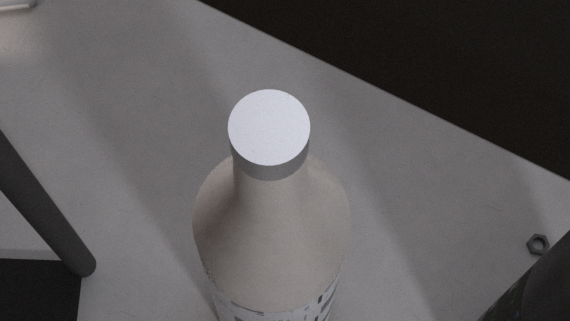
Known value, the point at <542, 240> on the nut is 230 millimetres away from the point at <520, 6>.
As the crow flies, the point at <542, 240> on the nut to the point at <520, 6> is 230 millimetres.
